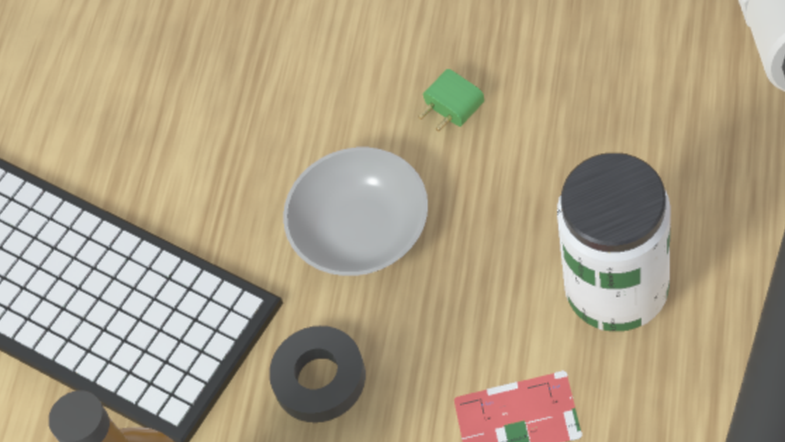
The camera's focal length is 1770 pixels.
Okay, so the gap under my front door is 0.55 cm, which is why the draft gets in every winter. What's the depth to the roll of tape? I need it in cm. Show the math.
Actual size ≈ 6.8 cm
Endpoints: (275, 395), (359, 353)
Apparent size = √((359 − 275)² + (395 − 353)²) = 94 px
Distance = focal length × actual size ÷ apparent size = 1770 × 6.8 ÷ 94 = 128.0 cm
